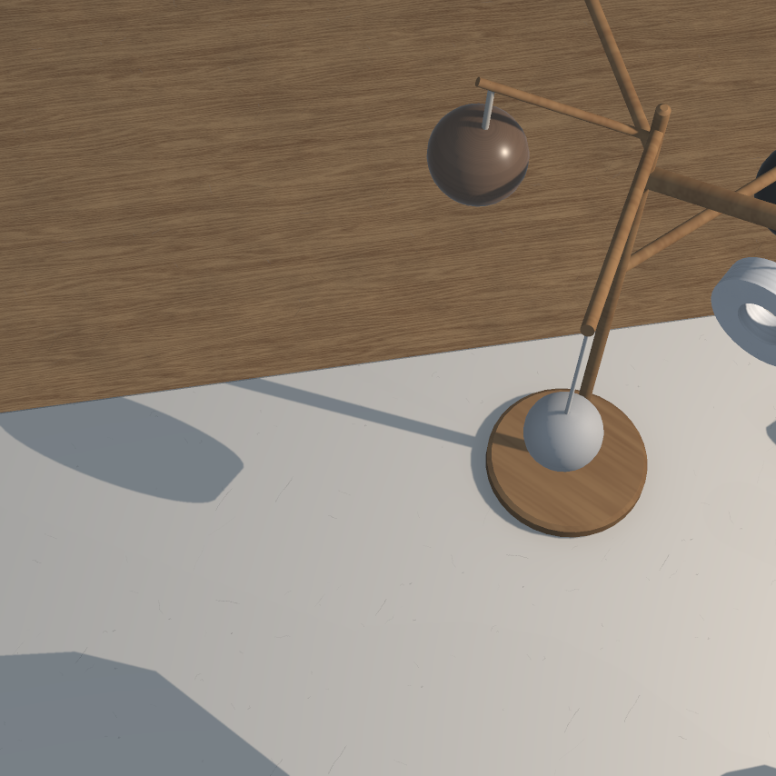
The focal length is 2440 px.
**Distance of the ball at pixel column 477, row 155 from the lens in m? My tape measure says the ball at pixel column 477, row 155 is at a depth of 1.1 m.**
1.1 m

